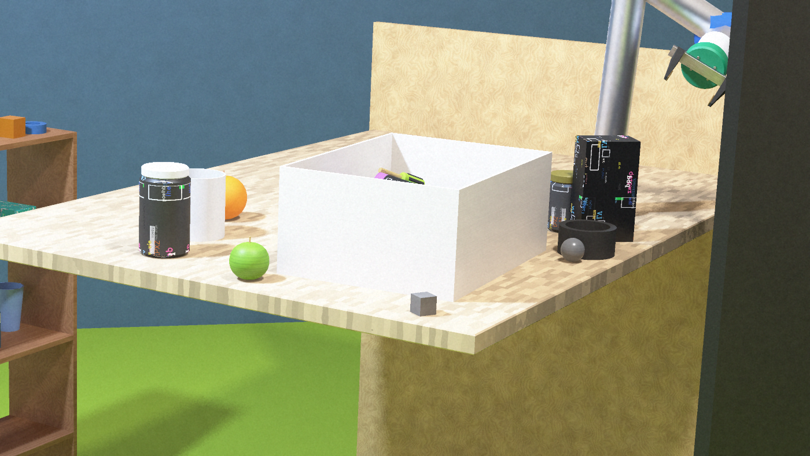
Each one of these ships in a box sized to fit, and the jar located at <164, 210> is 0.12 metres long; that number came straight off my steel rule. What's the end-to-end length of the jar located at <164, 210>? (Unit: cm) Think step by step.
Actual size ≈ 12.0 cm (from the question)
So the length is 12.0 cm.
